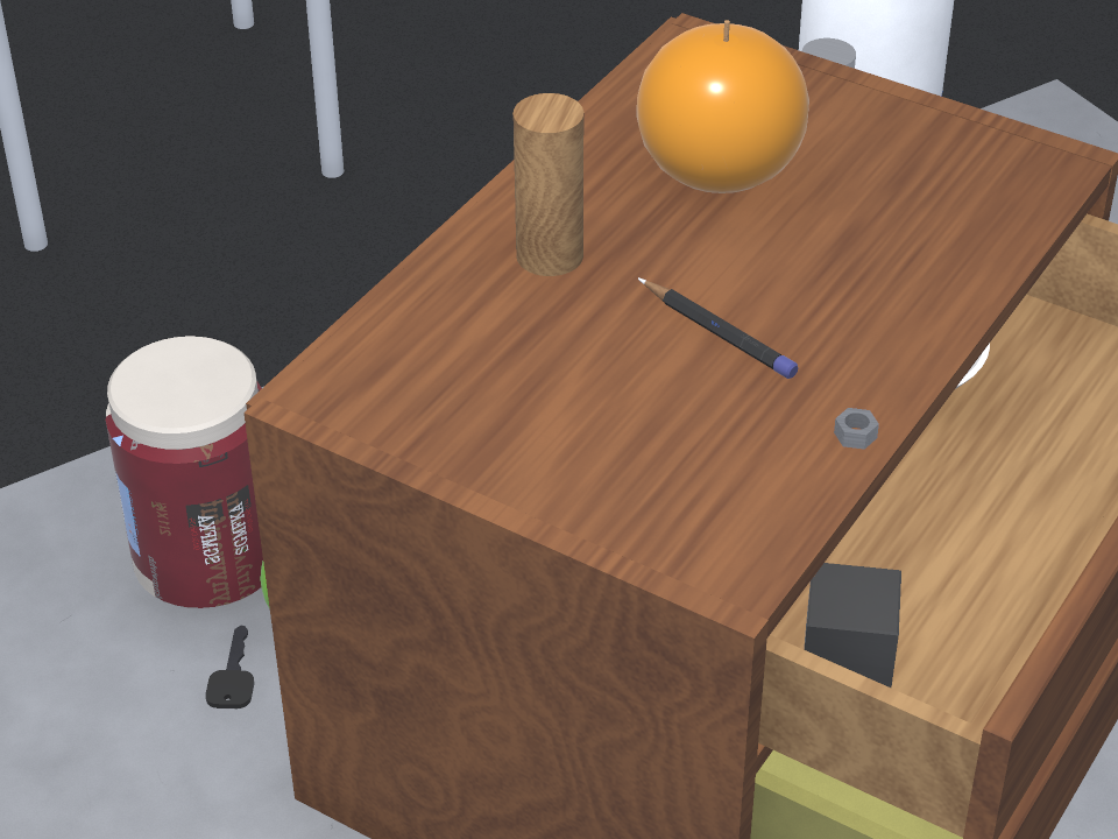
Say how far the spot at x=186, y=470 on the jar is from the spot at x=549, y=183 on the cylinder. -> 28.3 cm
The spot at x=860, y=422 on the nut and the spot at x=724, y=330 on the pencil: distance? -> 8 cm
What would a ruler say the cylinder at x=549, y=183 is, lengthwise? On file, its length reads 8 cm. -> 8 cm
